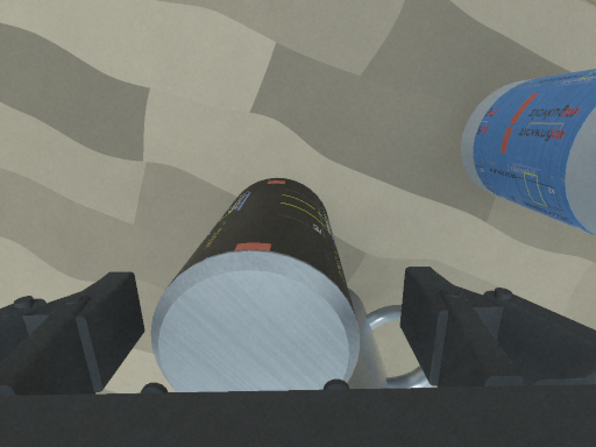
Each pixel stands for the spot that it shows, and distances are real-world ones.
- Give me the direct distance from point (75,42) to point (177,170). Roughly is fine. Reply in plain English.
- Straight line: 9 centimetres.
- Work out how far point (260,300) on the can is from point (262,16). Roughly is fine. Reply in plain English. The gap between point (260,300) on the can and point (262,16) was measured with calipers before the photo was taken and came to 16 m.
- It looks closer to 16 centimetres, so I'd double-check that 16 m.
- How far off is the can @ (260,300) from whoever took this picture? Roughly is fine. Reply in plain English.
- 9 centimetres, roughly.
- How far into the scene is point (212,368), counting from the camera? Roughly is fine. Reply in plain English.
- Its depth is about 10 centimetres.
